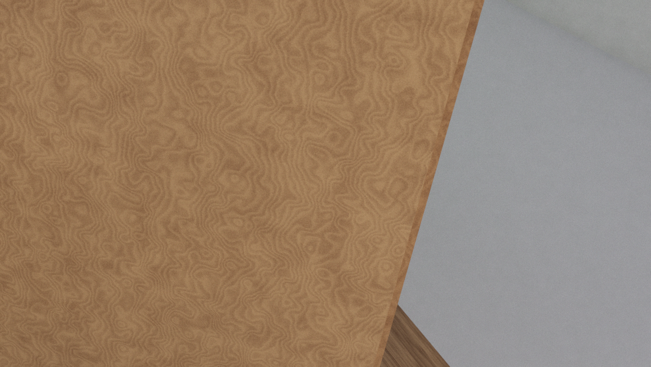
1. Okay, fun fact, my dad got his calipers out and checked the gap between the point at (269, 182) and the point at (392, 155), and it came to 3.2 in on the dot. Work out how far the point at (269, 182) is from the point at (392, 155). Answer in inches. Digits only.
3.2
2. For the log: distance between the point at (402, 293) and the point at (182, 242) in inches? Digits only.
96
